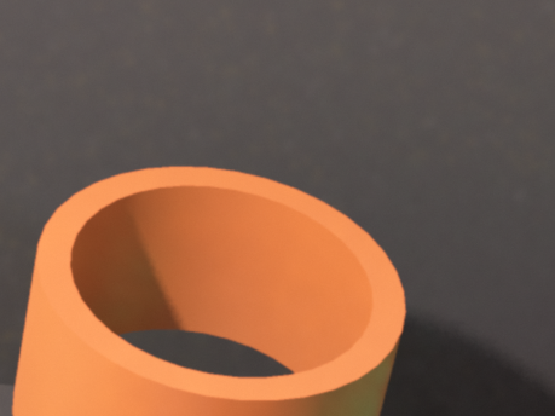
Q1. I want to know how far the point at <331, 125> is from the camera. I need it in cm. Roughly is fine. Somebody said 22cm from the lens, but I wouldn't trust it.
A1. 80cm

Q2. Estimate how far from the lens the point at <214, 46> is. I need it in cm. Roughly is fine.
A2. 78cm

